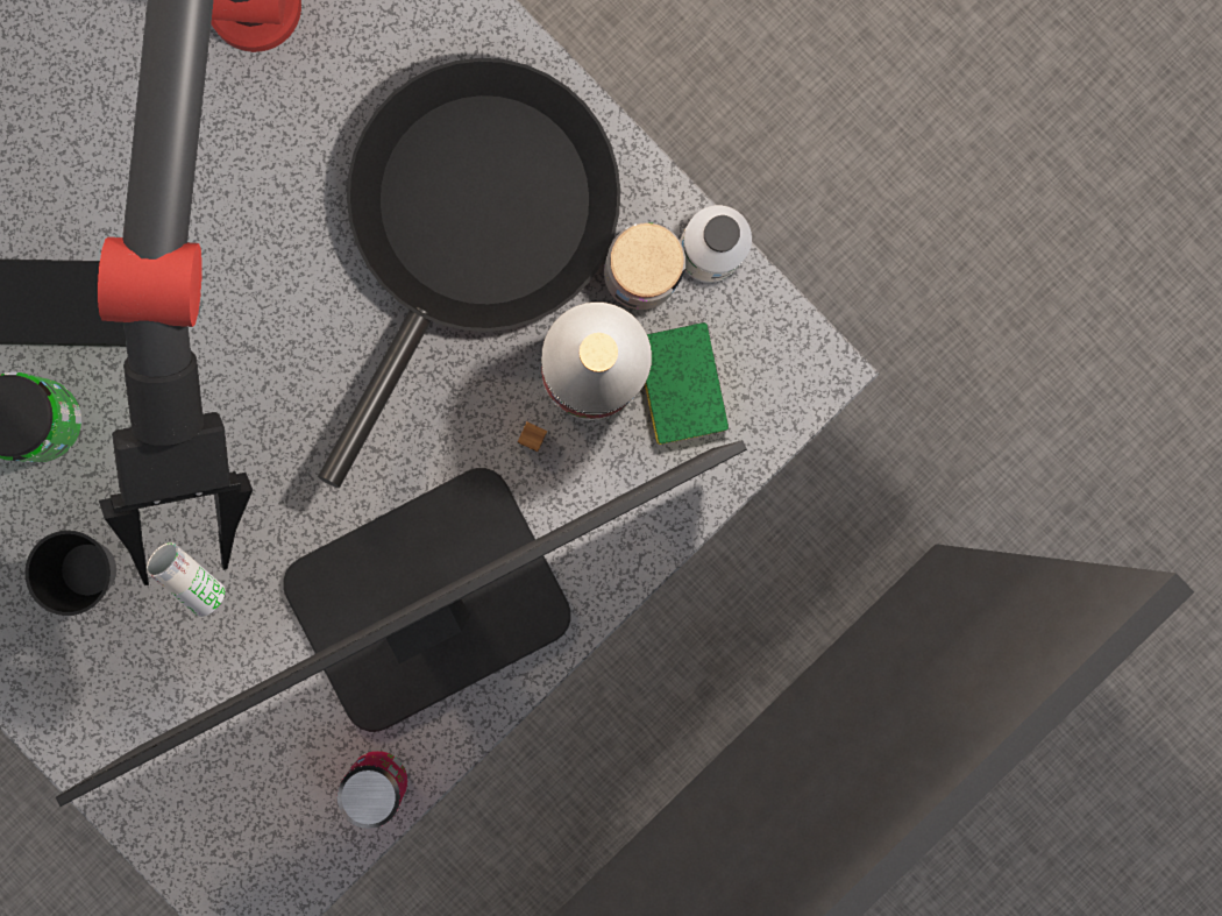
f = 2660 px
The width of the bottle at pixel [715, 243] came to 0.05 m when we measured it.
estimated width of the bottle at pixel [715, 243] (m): 0.05
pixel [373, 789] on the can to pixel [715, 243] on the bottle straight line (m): 0.48
